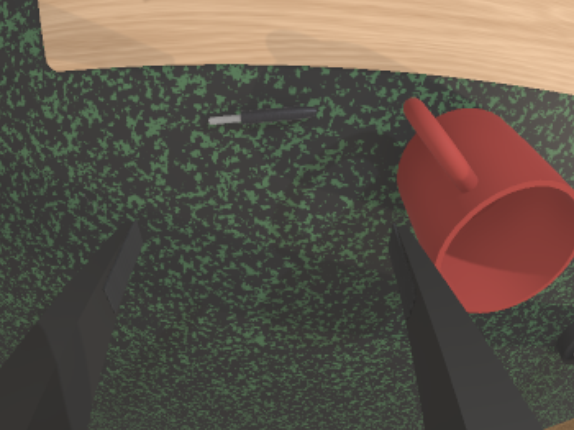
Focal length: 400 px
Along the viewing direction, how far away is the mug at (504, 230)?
Approx. 8.6 inches.
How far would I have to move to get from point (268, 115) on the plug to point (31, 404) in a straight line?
Approx. 6.6 inches.
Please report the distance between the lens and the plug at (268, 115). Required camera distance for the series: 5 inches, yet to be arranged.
Approx. 7.9 inches.
